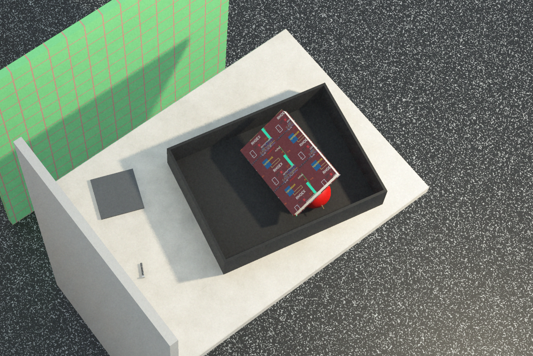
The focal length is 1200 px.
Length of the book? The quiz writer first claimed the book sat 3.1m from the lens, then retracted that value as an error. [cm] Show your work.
Distance from the camera: about 265.5 cm
Edge pixels: (261, 129), (317, 196)
Size in pixels = sqrt((317 - 261)^2 + (196 - 129)^2) = 87 px
Physical size = distance from the camera * size in pixels / focal length = 265.5 * 87 / 1200 = 19.2 cm
